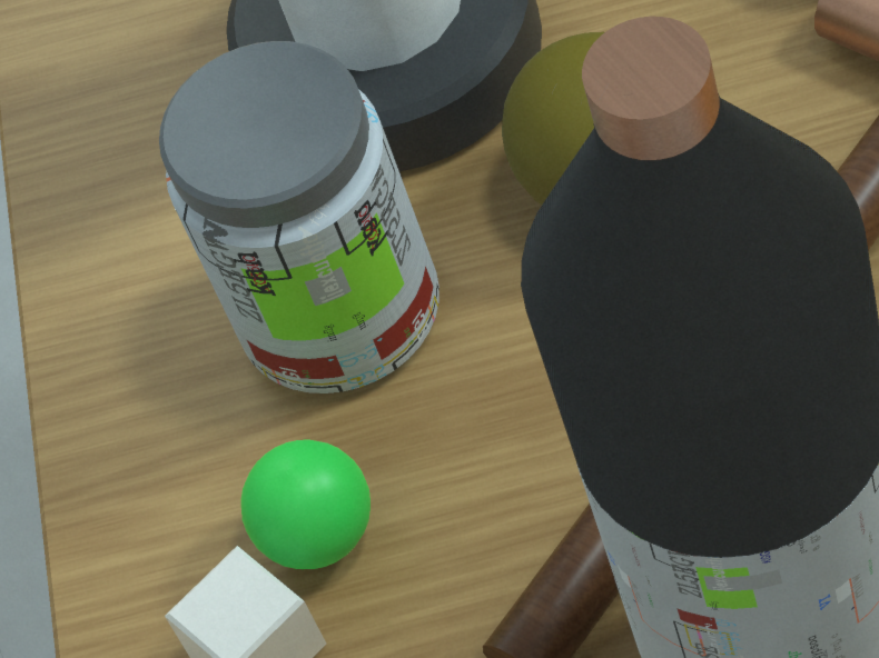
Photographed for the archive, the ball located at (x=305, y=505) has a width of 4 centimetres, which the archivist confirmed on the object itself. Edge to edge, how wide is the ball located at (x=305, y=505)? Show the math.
Physical span ≈ 4.0 cm (given)
No estimate is needed, so the answer is 4.0 cm.
